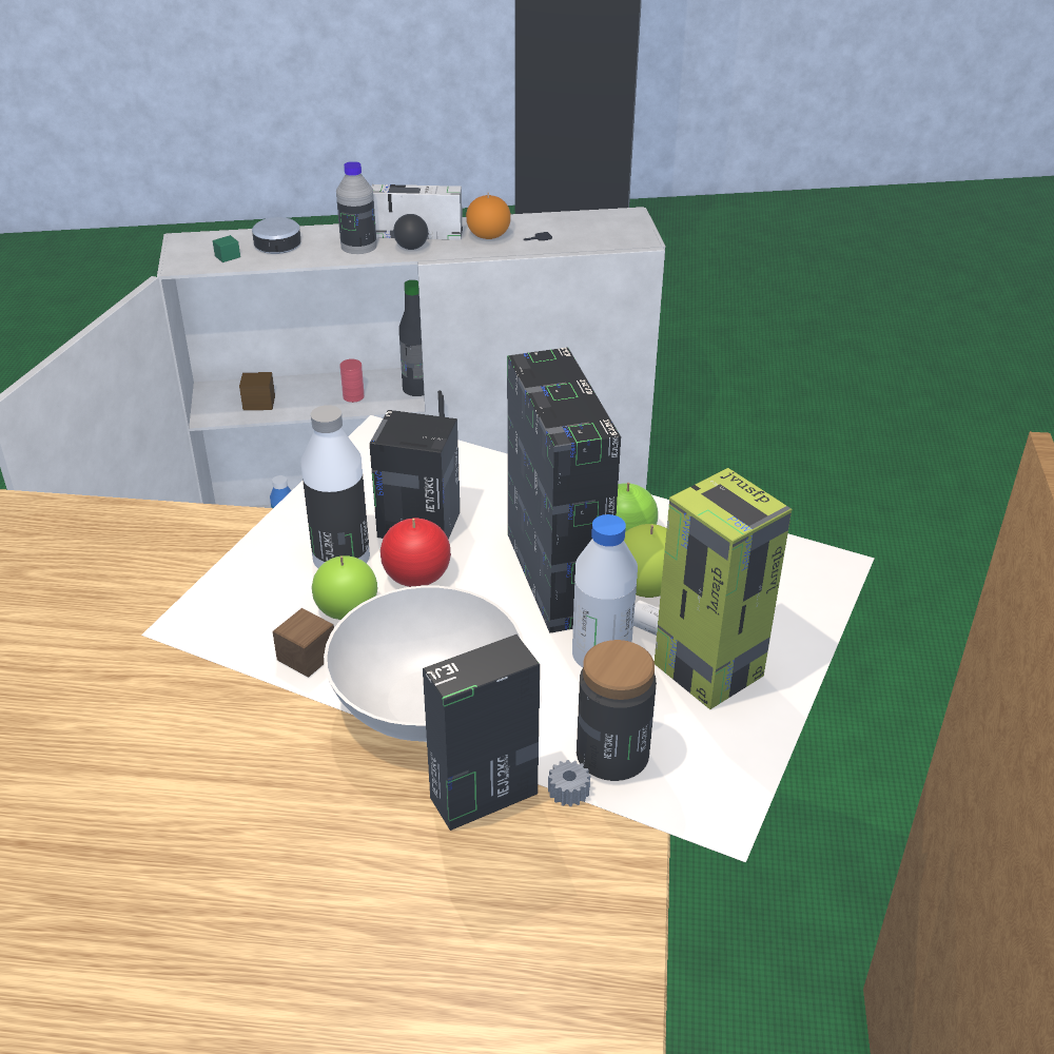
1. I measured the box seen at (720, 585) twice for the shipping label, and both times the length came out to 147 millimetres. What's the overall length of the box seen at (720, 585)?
147 millimetres
